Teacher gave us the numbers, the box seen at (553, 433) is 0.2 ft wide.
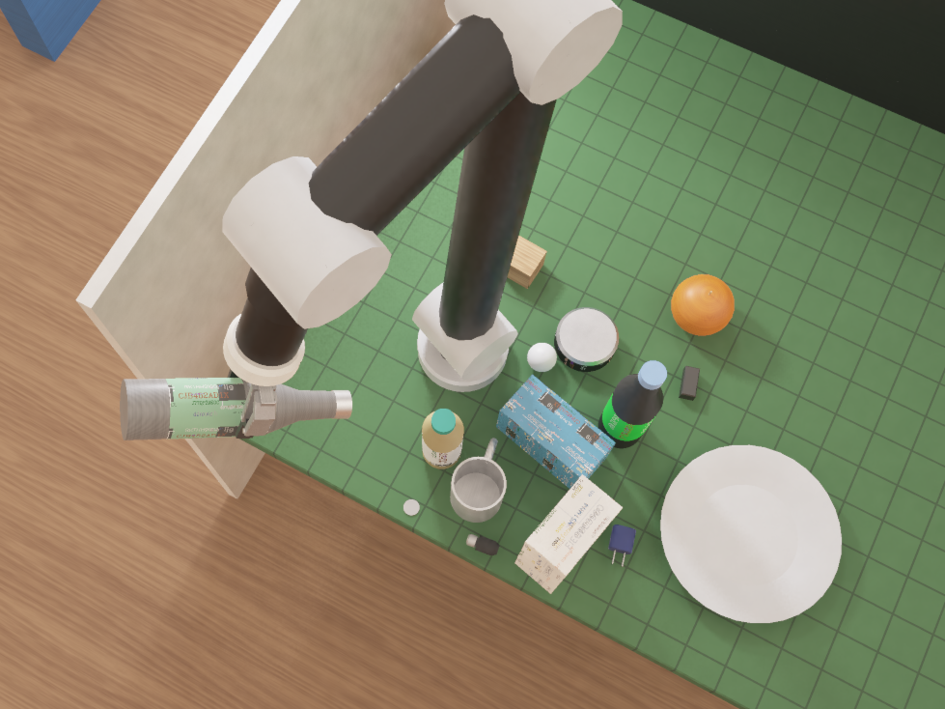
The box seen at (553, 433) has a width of 0.2 ft.
